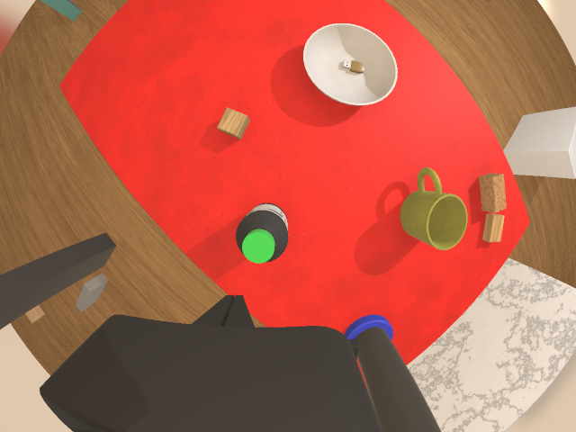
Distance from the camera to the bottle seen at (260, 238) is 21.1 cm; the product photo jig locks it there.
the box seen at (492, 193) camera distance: 29.7 cm.
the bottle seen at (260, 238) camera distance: 21.1 cm.
